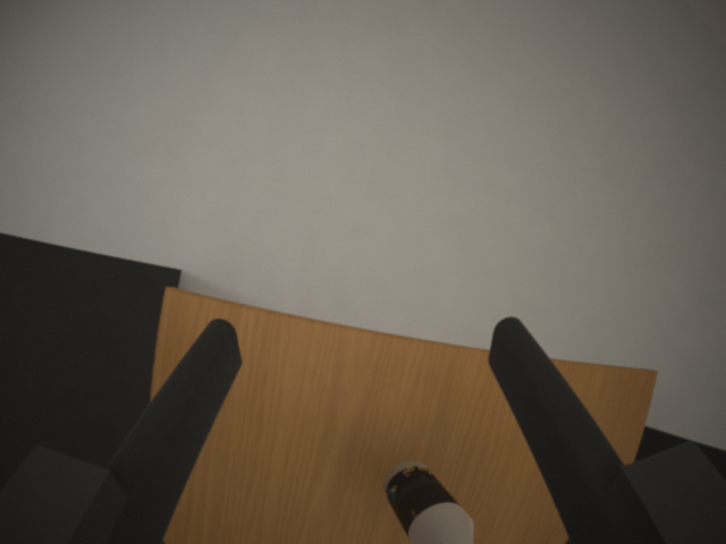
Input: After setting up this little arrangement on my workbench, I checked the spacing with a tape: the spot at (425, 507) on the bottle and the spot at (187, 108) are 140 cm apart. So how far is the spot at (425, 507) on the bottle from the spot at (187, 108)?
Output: 140 cm.
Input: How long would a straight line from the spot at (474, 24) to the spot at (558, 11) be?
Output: 81.2 cm.
